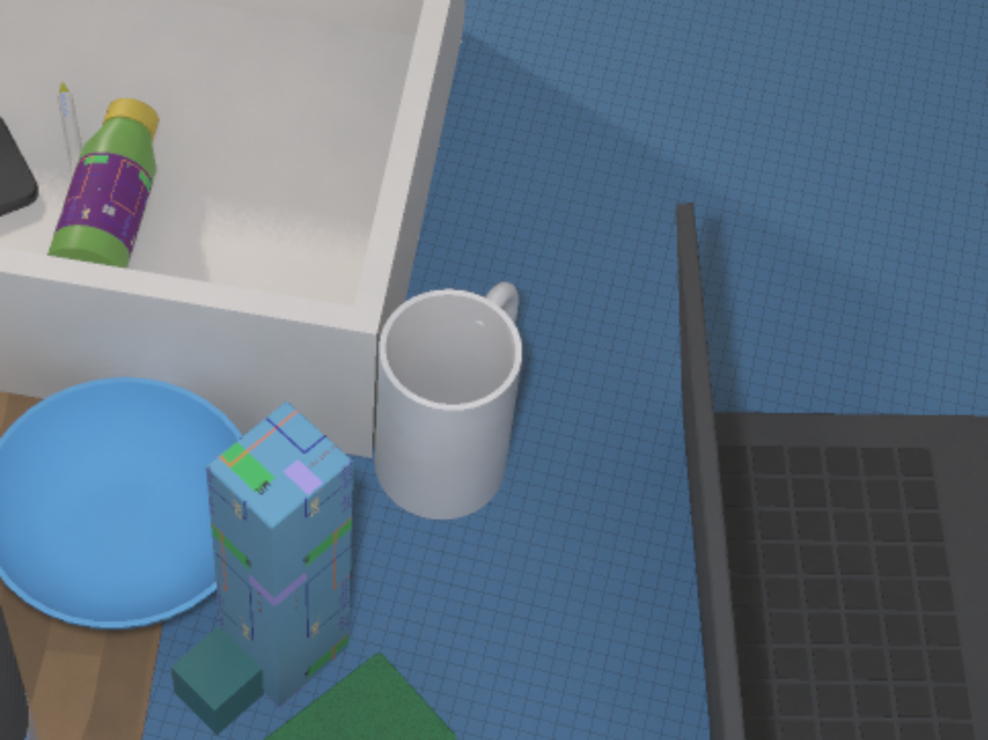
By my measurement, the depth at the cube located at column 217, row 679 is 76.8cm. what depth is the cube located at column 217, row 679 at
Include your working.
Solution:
Depth = 76.8 cm (from the question)
No estimate is needed, so the answer is 76.8 cm.
